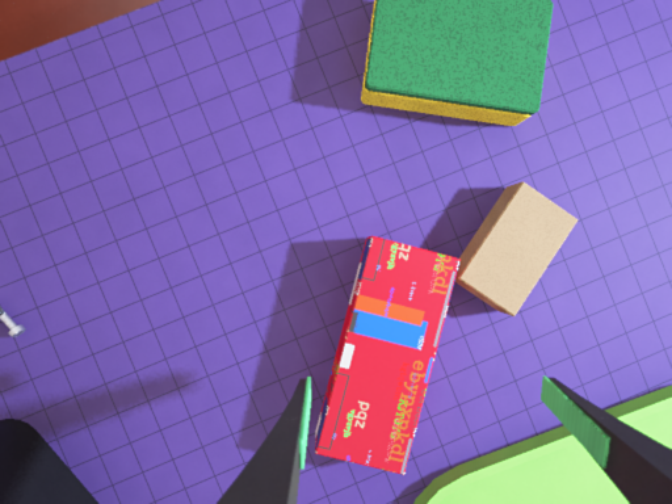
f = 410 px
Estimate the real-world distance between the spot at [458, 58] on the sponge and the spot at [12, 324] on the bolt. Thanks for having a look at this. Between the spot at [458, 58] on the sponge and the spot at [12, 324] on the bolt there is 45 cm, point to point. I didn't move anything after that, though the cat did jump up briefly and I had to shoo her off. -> 45 cm
